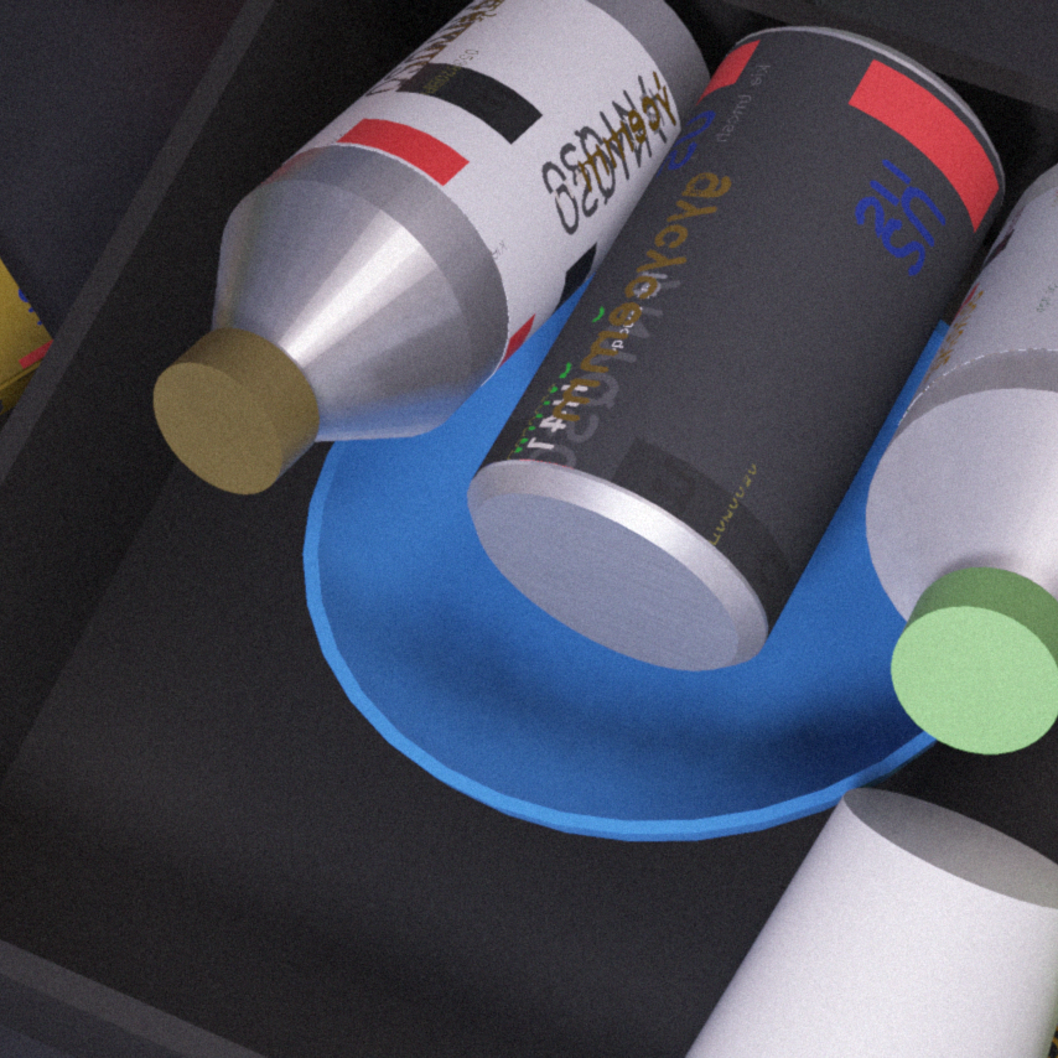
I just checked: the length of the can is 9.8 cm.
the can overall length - 9.8 cm
